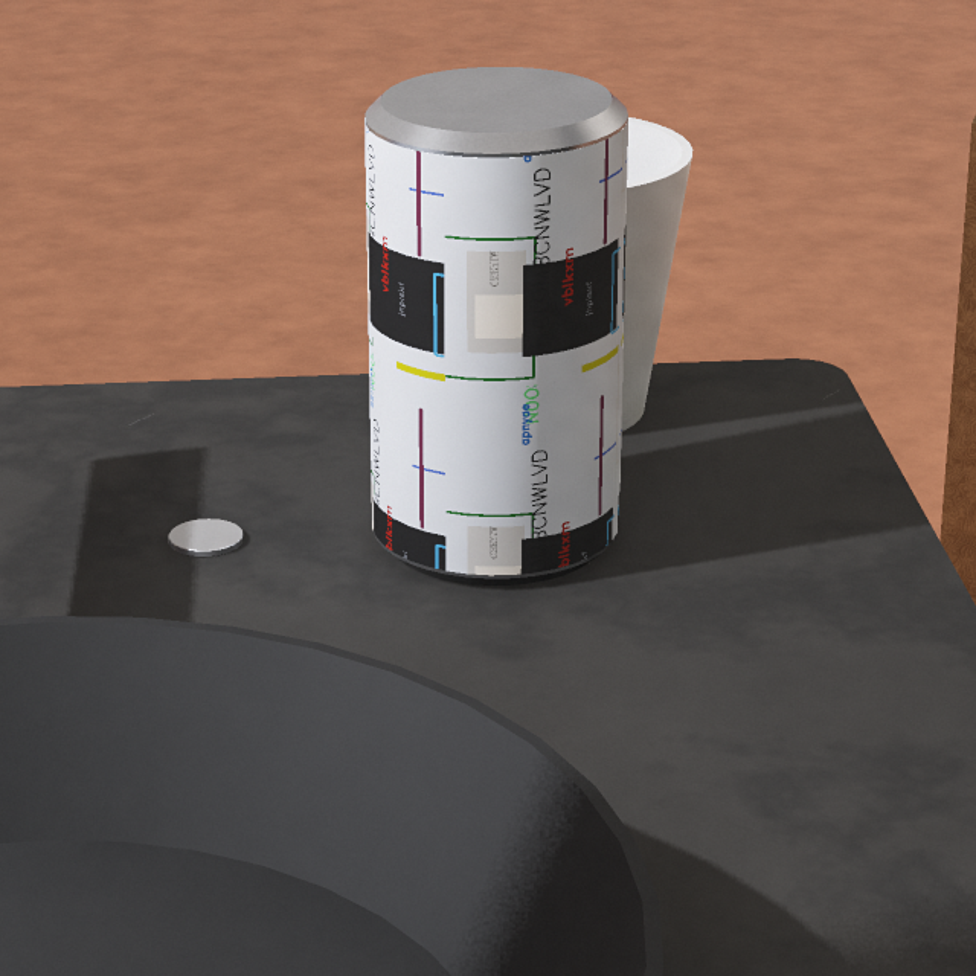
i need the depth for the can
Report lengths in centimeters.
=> 68.1 centimetres.
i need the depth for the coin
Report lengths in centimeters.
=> 74.3 centimetres.
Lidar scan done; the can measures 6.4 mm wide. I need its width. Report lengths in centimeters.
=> 6.4 mm can't be right. It looks like about 6.4 centimetres.
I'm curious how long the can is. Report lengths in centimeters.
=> 13.3 centimetres.
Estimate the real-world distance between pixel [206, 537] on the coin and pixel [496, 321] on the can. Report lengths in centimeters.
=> 11 centimetres.
